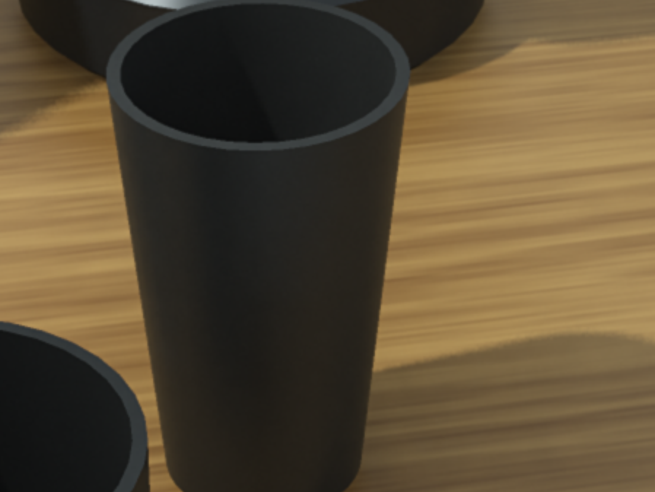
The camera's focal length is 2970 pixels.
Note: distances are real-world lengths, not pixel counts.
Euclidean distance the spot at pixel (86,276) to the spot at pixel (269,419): 11 cm
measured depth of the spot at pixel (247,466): 67 cm
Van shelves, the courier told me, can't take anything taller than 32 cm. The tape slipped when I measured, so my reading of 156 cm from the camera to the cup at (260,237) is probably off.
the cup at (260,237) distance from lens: 62 cm
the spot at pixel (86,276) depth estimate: 76 cm
